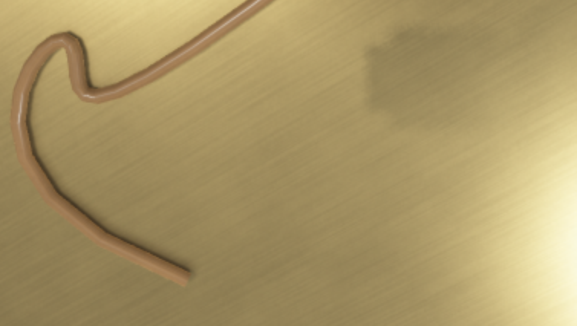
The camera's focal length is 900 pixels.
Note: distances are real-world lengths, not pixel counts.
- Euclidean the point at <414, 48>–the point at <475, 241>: 2.9 inches
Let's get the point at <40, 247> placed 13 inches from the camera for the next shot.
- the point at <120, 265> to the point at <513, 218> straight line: 5.6 inches
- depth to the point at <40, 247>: 13.3 inches
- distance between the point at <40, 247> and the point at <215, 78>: 3.8 inches
